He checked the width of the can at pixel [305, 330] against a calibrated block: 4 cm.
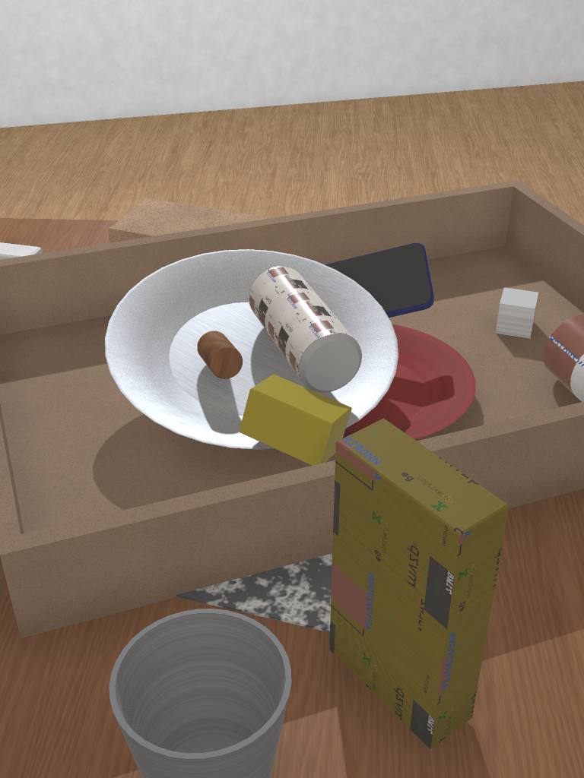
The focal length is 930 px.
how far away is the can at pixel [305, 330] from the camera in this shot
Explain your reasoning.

True size ≈ 4.0 cm (from the question)
Opposite edges: (279, 349), (328, 308)
Size in the image = √((328 − 279)² + (349 − 308)²) = 64 px
Distance = focal length × true size ÷ size in the image = 930 × 4.0 ÷ 64 = 58.1 cm
